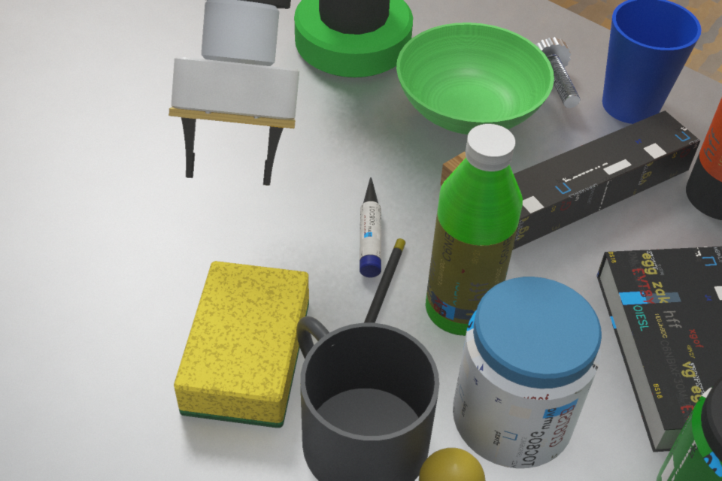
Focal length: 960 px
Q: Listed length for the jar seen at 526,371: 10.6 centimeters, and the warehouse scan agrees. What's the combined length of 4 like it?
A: 42.4 centimeters
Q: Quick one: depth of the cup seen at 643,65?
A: 66.8 centimeters
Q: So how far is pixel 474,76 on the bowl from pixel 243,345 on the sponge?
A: 31.5 centimeters
